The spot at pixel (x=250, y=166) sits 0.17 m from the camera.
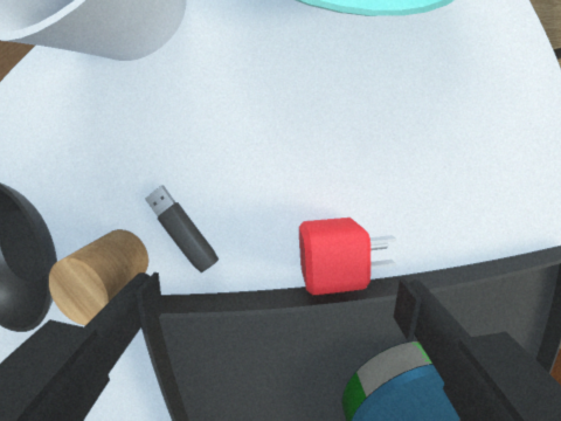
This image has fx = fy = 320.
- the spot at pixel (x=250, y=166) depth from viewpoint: 0.17 m.
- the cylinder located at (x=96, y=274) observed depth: 0.12 m.
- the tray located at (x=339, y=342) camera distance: 0.188 m.
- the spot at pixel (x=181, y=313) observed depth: 0.158 m.
